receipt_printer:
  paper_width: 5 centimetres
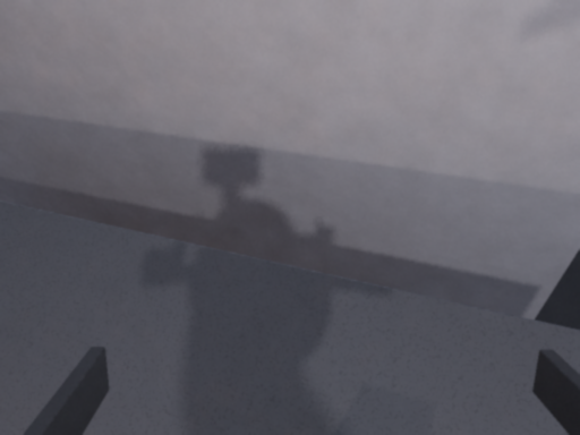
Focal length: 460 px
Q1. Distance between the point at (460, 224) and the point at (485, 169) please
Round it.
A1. The segment joining the point at (460, 224) and the point at (485, 169) has a length of 14 centimetres.

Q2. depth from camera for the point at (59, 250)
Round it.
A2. The point at (59, 250) is at a depth of 42 centimetres.

